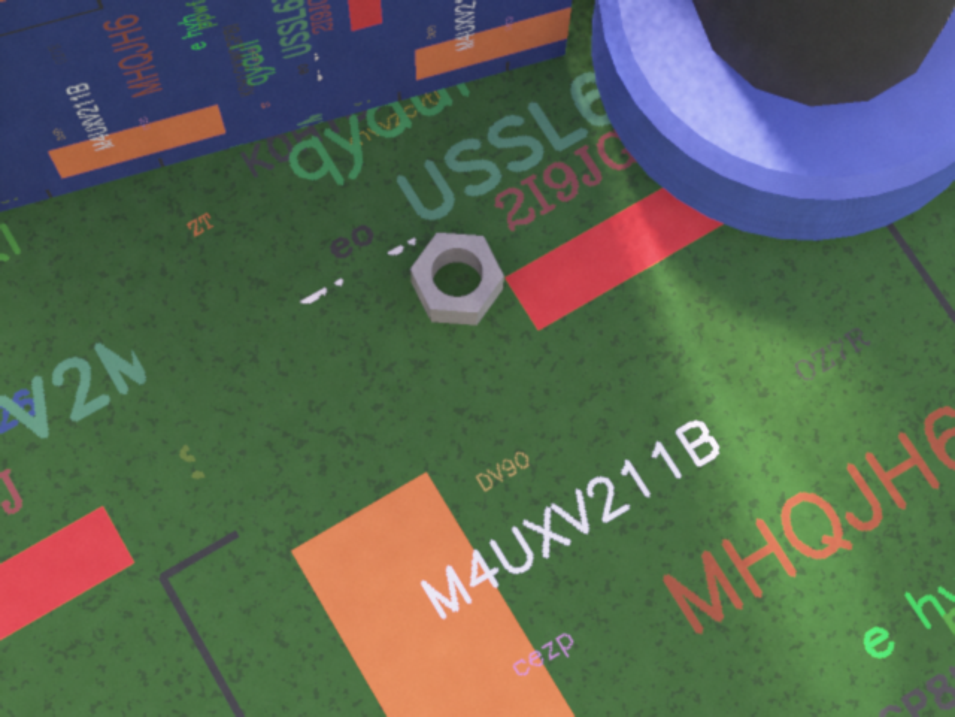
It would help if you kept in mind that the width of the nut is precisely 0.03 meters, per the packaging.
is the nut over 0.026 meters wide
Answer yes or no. yes
